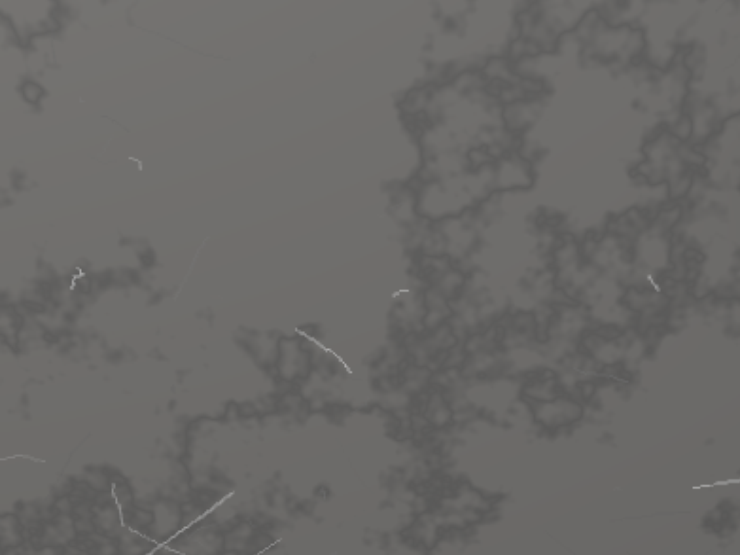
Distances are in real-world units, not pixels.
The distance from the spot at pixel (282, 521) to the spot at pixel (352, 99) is 78mm.
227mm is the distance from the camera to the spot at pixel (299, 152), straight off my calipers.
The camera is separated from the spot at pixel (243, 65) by 221mm.
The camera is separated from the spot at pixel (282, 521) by 256mm.
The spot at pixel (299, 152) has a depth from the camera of 227mm.
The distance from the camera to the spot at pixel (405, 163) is 227mm.
